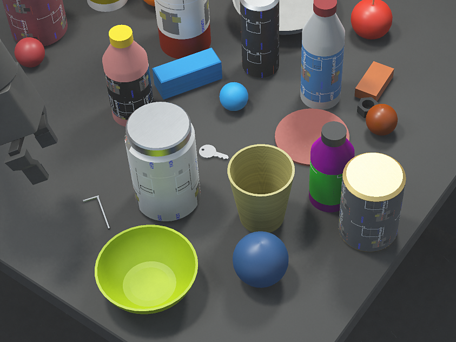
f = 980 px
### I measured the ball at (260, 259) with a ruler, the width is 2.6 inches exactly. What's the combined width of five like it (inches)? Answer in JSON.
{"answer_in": 13}

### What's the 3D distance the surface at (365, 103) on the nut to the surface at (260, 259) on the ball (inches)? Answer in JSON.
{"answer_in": 13.3}

